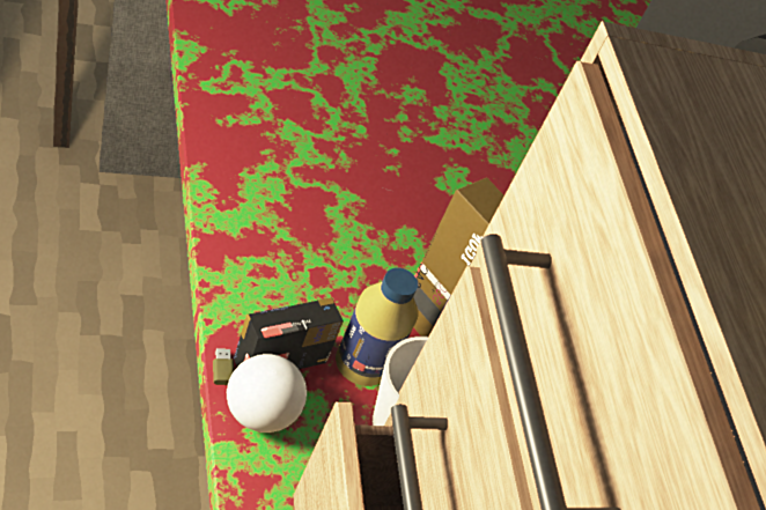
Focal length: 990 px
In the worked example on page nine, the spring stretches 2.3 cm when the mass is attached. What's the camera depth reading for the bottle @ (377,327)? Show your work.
True size ≈ 5.1 cm
Edge pixels: (353, 313), (405, 338)
Size in the image = sqrt((405 - 353)^2 + (338 - 313)^2) = 58 px
Depth = focal length * true size / size in the image = 990 * 5.1 / 58 = 87.1 cm
